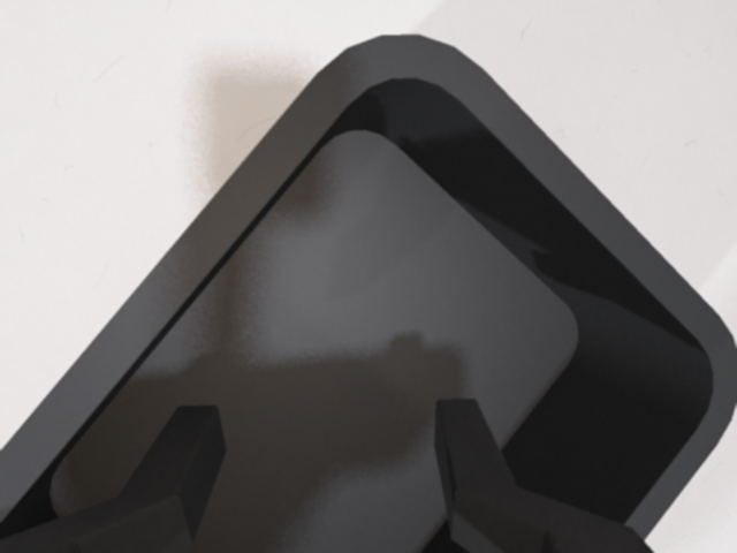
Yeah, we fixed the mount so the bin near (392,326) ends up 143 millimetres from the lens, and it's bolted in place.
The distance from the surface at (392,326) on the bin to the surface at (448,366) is 24 millimetres.
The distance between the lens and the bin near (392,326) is 143 millimetres.
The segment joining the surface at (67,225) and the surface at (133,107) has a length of 37 millimetres.
